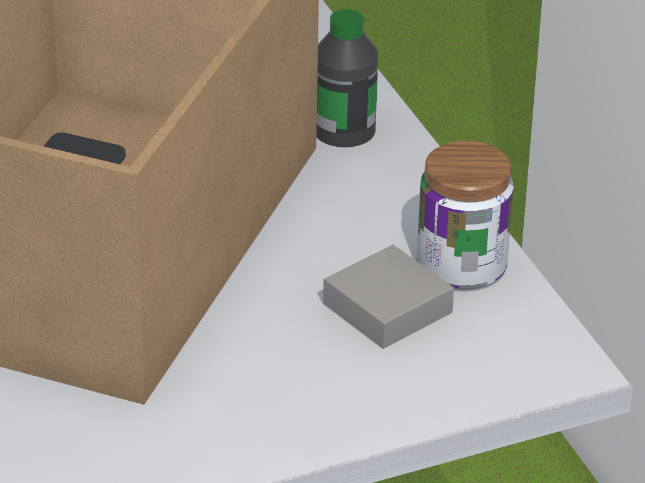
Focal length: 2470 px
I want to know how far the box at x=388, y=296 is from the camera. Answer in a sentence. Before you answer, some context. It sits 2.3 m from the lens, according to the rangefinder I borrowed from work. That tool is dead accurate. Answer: You said it's 2.3 m.
